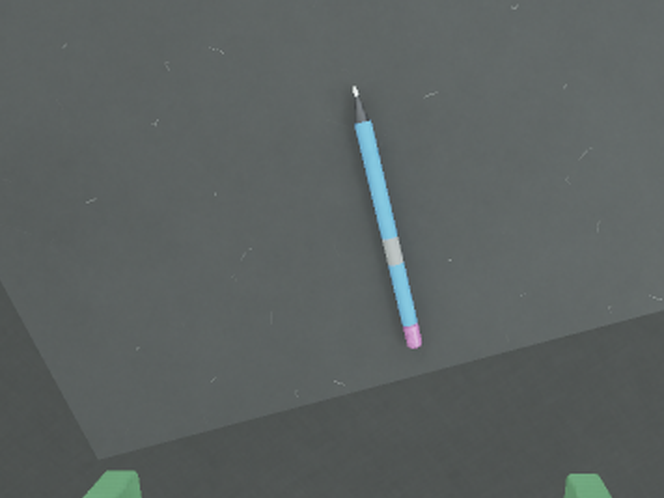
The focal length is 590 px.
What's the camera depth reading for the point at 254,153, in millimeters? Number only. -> 288
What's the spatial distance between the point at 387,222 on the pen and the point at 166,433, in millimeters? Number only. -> 171
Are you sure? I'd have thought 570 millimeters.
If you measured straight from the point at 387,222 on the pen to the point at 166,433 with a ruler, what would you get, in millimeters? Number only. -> 171
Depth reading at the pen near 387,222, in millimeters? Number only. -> 280
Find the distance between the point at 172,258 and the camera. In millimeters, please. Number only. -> 305
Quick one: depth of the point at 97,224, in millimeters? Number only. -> 305
